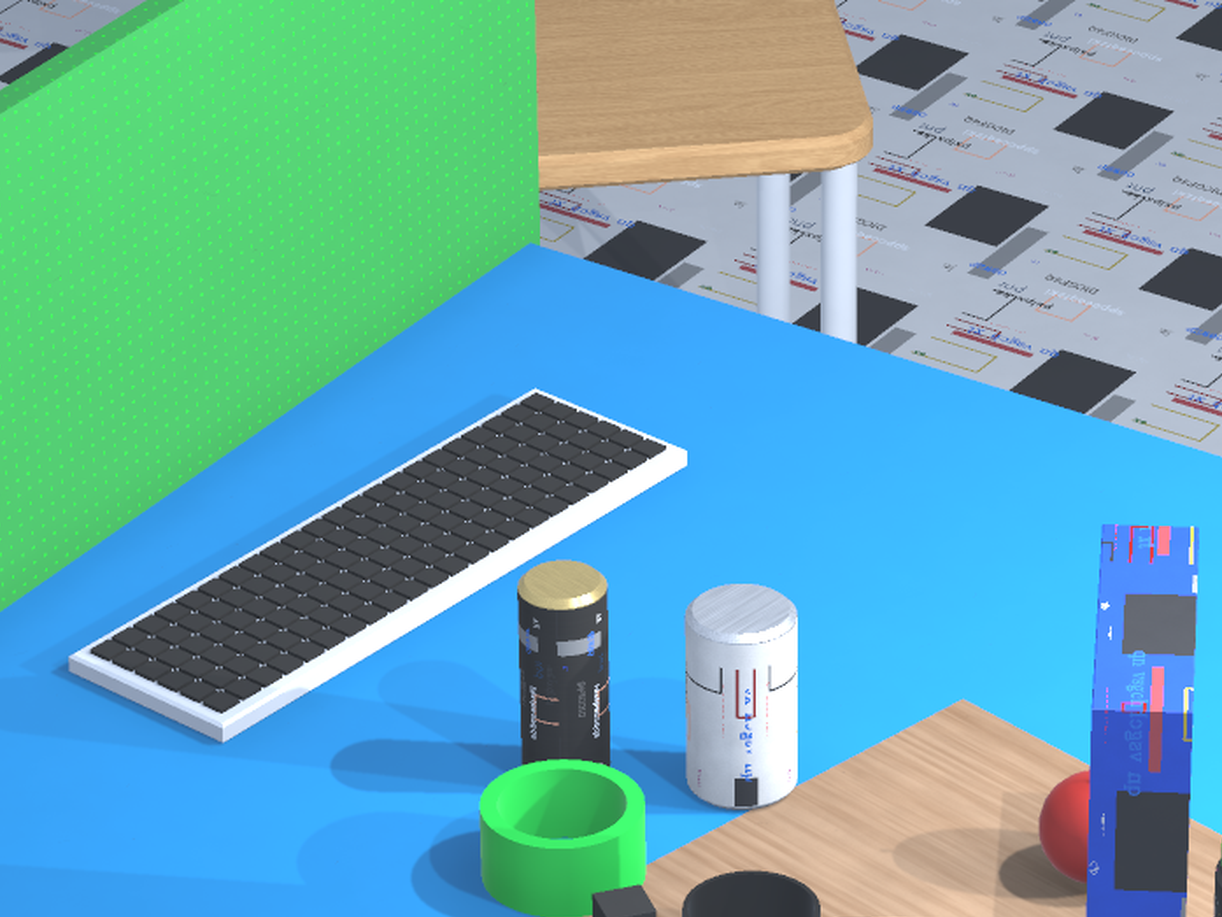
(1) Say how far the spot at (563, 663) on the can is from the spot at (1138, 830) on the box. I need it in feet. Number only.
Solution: 1.6
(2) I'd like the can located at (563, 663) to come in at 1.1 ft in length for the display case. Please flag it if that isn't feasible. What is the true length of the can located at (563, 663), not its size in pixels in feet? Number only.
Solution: 0.4
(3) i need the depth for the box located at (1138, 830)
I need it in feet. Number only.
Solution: 12.4
